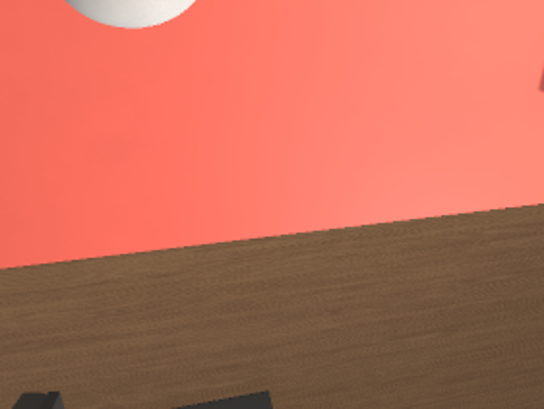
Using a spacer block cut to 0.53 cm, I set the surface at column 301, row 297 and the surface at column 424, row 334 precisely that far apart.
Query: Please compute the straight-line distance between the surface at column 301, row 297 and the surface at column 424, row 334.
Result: It looks closer to 0.53 m, so I'd double-check that 0.53 cm.
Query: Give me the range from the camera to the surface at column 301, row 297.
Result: About 2.07 m
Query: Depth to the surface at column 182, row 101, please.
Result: About 0.33 m
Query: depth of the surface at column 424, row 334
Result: About 2.36 m
